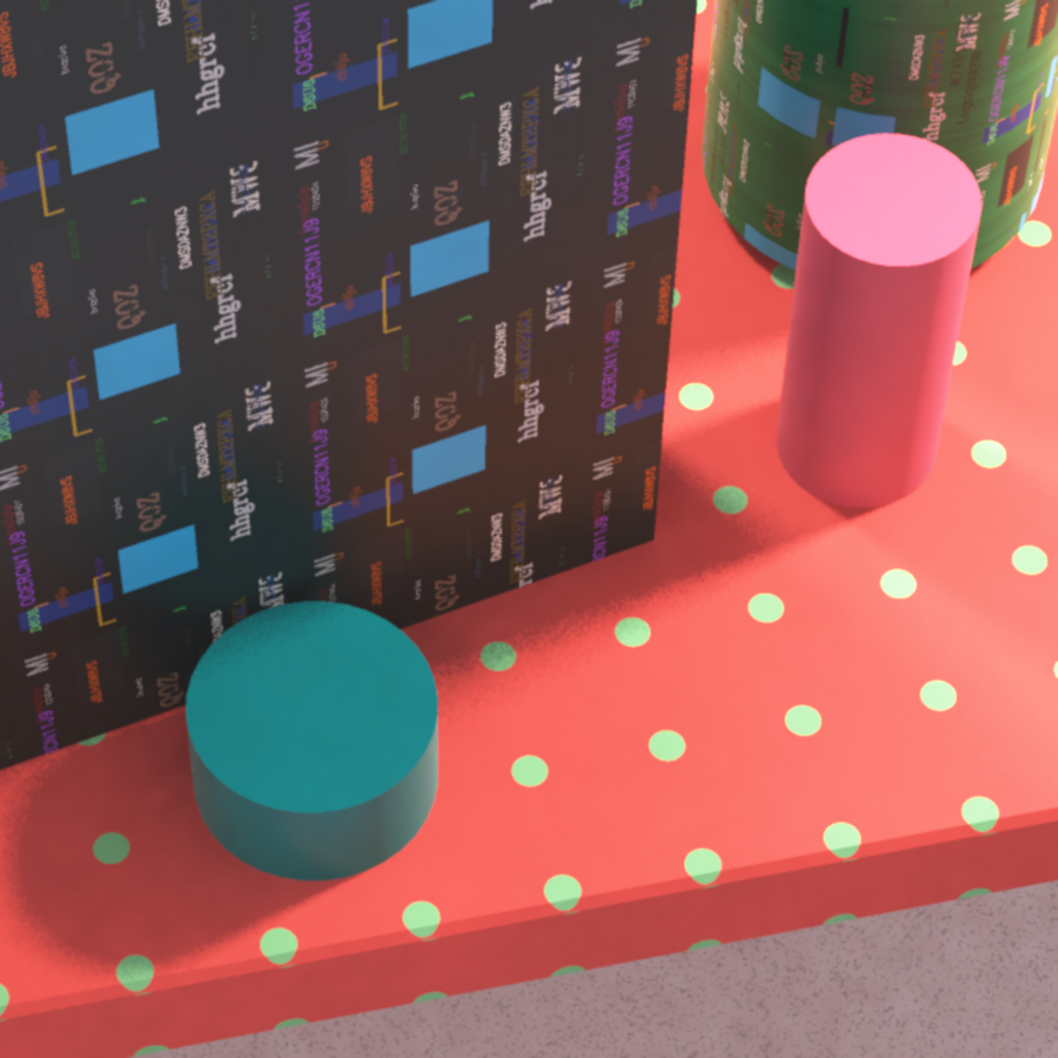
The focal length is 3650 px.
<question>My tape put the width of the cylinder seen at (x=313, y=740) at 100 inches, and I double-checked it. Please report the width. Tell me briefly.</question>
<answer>Roughly 2 inches. The 100 inches figure must have the wrong number or unit.</answer>
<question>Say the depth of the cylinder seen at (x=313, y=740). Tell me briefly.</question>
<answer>Its depth is about 29.4 inches.</answer>
